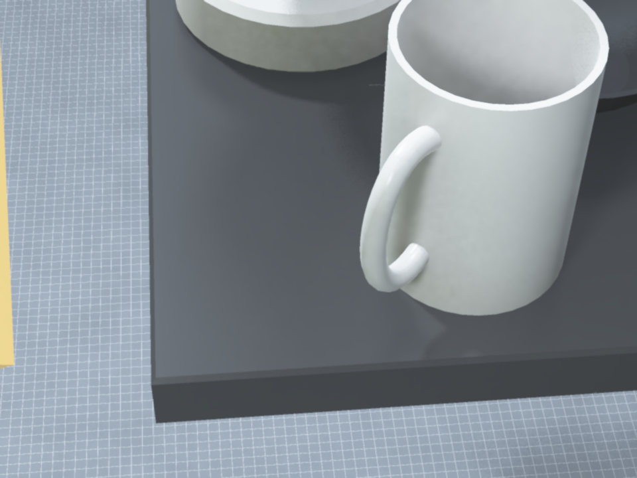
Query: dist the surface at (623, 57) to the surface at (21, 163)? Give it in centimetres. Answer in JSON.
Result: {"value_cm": 107.3}
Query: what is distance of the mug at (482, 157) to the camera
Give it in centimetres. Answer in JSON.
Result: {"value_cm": 49.8}
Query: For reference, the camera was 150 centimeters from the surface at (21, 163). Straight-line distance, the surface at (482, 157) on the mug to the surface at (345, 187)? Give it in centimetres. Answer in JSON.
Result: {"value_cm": 11.4}
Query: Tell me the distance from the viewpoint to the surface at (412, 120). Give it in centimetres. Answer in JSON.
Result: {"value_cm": 46.7}
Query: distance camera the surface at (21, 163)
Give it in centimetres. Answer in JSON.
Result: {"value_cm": 150}
